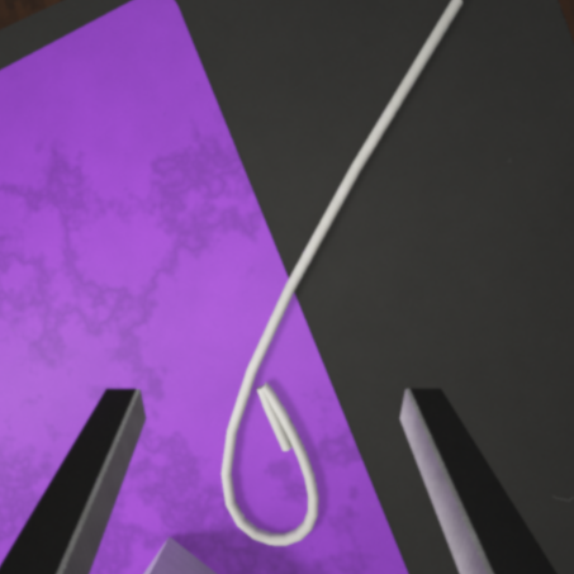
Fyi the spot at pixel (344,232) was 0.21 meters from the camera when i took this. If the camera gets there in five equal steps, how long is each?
0.042 meters

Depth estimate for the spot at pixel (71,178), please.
~0.218 meters

